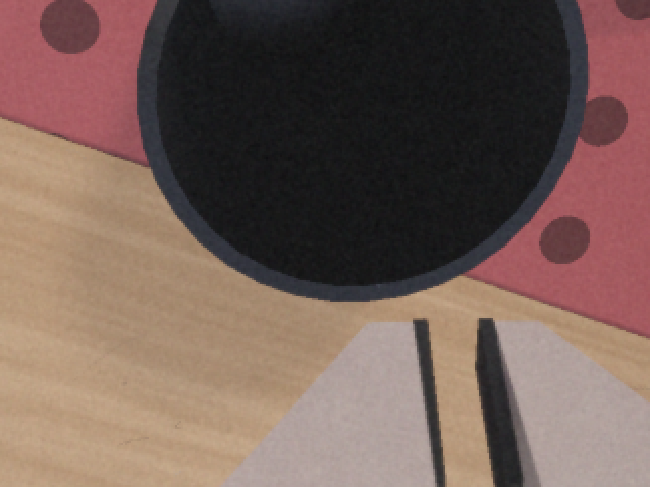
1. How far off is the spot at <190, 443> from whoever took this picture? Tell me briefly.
33.1 cm, roughly.
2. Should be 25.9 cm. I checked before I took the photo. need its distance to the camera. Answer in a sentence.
That's 25.9 cm.
